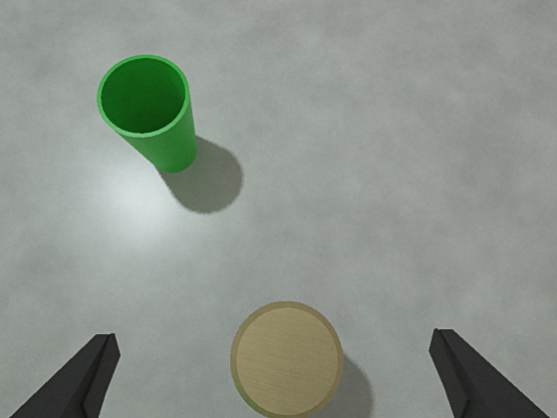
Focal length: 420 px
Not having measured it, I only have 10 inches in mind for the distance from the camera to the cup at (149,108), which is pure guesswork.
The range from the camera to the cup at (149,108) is 14.2 inches.
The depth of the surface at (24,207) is 14.9 inches.
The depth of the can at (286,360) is 9.4 inches.
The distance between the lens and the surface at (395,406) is 13.7 inches.
